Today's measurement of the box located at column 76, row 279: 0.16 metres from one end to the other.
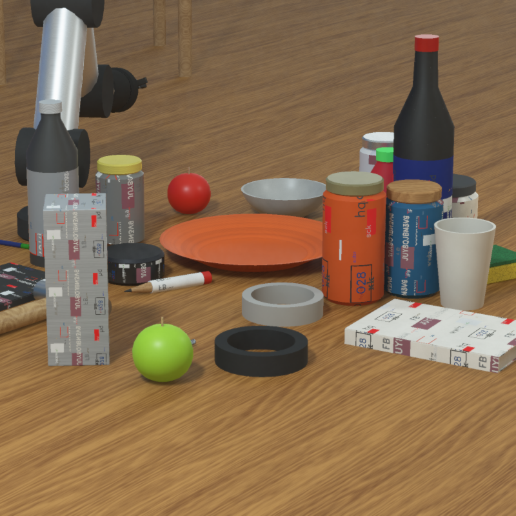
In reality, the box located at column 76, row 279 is 0.06 metres wide.
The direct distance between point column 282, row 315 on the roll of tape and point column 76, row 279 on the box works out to 0.24 metres.
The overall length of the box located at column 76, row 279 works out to 0.16 metres.
